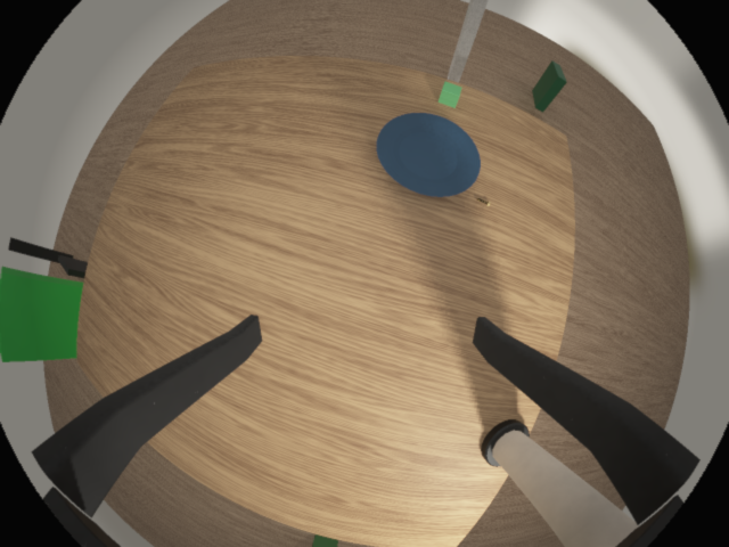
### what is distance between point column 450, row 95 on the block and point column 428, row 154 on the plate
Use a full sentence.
Measured in 3D, the distance from point column 450, row 95 on the block to point column 428, row 154 on the plate is 15.4 centimeters.

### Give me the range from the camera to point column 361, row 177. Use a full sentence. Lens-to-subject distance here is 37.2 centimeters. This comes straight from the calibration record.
The depth of point column 361, row 177 is 37.2 centimeters.

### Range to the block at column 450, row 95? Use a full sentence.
The depth of the block at column 450, row 95 is 36.6 centimeters.

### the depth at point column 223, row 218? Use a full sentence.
The z-distance from the camera to point column 223, row 218 is 36.7 centimeters.

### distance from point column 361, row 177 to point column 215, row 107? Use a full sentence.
The direct distance between point column 361, row 177 and point column 215, row 107 works out to 42.6 centimeters.

